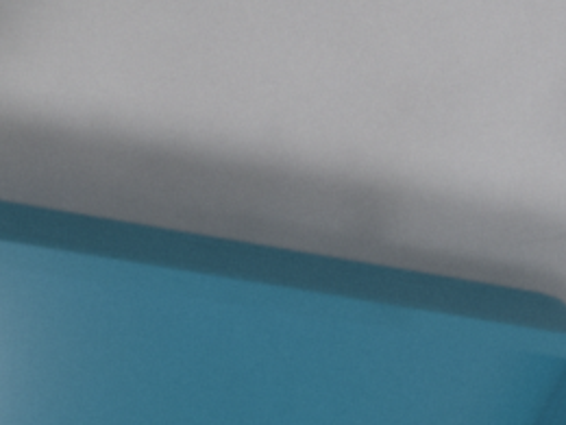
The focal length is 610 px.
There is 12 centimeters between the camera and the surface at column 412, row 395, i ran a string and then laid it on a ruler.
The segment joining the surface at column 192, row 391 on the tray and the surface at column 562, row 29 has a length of 8.3 centimeters.
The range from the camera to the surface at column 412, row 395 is 12 centimeters.
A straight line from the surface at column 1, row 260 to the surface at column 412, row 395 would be 7.6 centimeters long.
